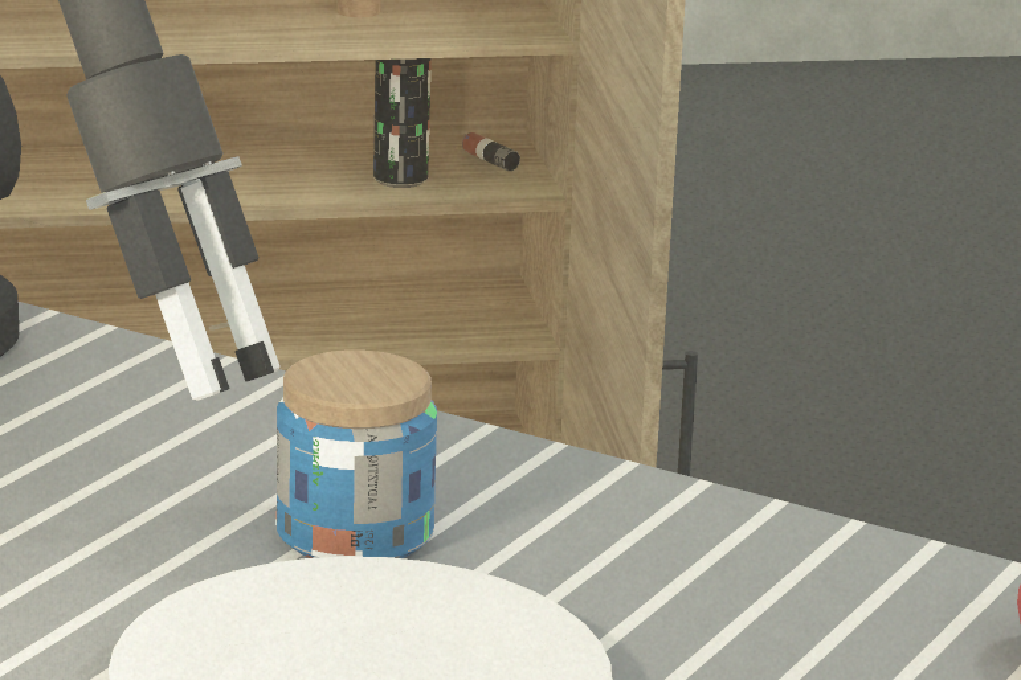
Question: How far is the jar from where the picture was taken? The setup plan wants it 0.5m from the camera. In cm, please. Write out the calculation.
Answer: Physical size ≈ 8.7 cm
Endpoints: (277, 453), (435, 453)
Size in pixels = 435 - 277 = 158 px
Focal length ≈ 2920 px
Depth = focal length × physical size / size in pixels = 2920 × 8.7 / 158 = 160.8 cm
